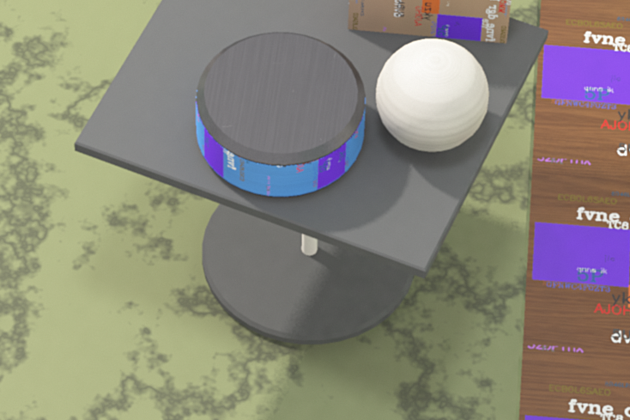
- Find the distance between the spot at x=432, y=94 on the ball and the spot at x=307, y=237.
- The distance is about 0.19 m.
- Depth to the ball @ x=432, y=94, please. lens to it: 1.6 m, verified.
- The camera is 1.6 m from the ball @ x=432, y=94.
